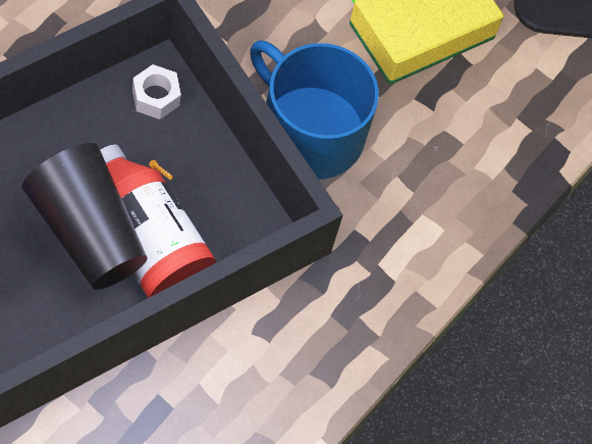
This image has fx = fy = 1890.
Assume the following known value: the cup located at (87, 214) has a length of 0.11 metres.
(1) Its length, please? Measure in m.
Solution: 0.11 metres
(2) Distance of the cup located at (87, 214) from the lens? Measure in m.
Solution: around 1.45 metres
